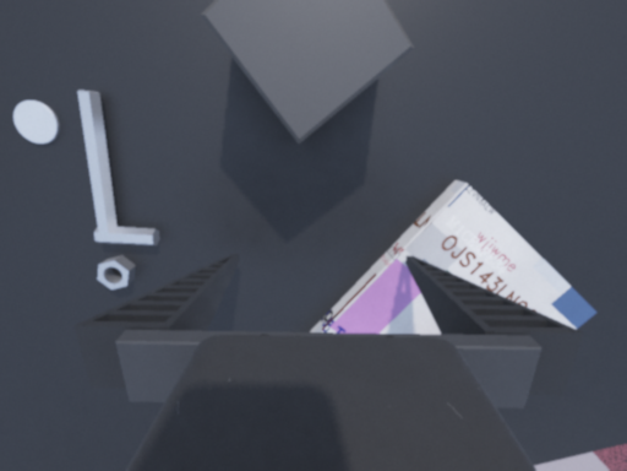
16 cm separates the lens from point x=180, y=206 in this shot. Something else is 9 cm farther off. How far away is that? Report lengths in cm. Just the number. 25
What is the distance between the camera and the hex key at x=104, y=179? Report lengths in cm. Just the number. 14.8
